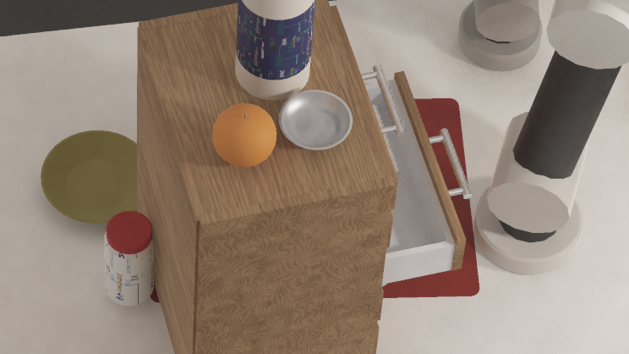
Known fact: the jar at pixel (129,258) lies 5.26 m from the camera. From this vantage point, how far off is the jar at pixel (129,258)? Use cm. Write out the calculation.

Distance from the camera ≈ 526.0 cm (as stated)
There's nothing to calculate: the depth is 526.0 cm.
